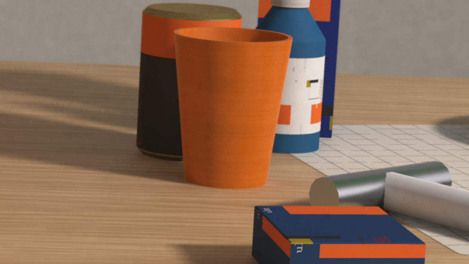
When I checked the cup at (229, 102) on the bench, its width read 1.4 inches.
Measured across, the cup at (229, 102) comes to 1.4 inches.
